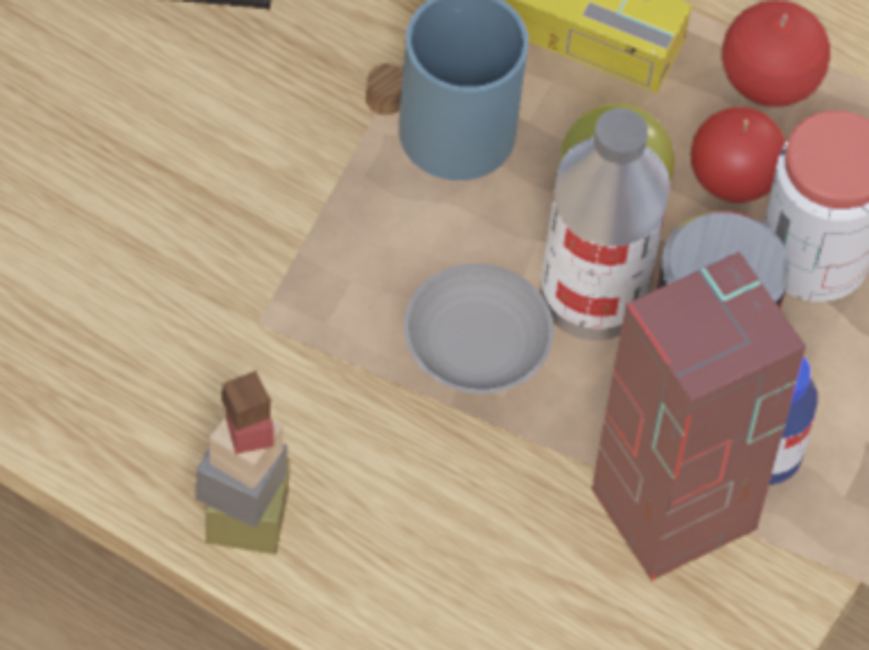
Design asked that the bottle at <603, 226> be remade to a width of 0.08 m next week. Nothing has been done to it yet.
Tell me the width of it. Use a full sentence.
The width of the bottle at <603, 226> is 0.06 m.
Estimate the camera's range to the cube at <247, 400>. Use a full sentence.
The cube at <247, 400> has a depth from the camera of 2.24 m.
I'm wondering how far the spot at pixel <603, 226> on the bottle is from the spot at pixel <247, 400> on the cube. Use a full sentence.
The straight-line distance between the spot at pixel <247, 400> on the cube and the spot at pixel <603, 226> on the bottle is 0.25 m.
